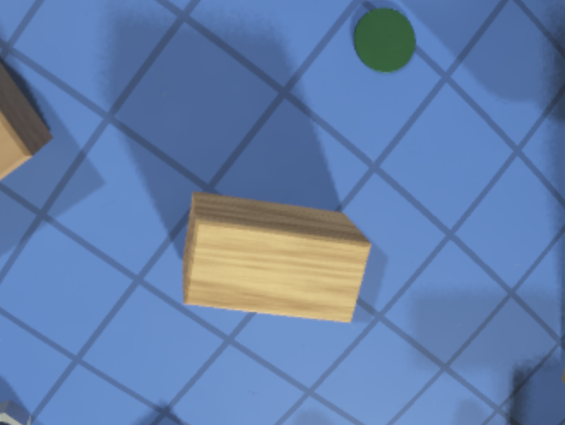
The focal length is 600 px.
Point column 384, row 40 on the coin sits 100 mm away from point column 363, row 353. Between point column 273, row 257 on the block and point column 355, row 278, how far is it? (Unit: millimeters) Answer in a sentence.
Point column 273, row 257 on the block and point column 355, row 278 are 23 mm apart.
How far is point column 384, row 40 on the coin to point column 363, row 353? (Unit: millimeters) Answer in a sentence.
In the real scene, point column 384, row 40 on the coin and point column 363, row 353 are separated by 100 mm, point to point.
